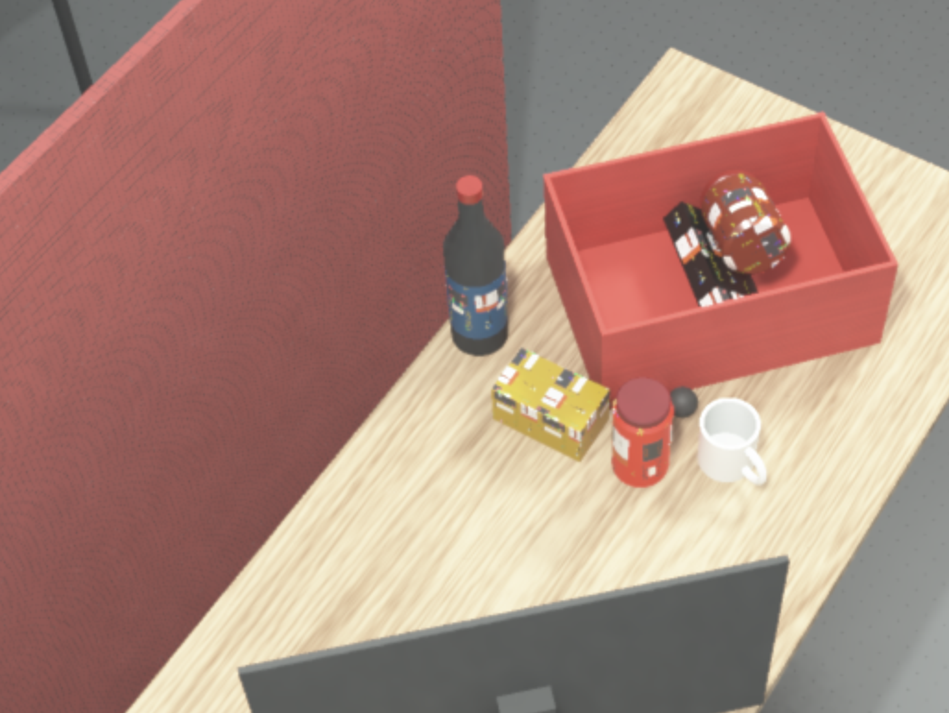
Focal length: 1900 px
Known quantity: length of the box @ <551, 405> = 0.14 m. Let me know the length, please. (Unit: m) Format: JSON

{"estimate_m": 0.14}

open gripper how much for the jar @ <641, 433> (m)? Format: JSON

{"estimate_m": 0.07}

